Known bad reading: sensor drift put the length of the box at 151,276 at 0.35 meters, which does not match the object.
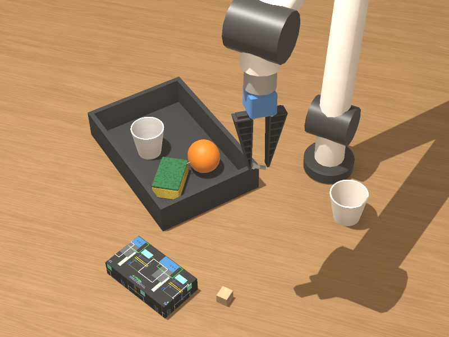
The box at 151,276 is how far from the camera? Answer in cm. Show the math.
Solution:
True span: about 18.5 cm
Opposite edges: (119, 250), (184, 301)
Span in the image = sqrt((184 - 119)^2 + (301 - 250)^2) = 83 px
Focal length: about 890 px
Distance = focal length * true span / span in the image = 890 * 18.5 / 83 = 198.4 cm
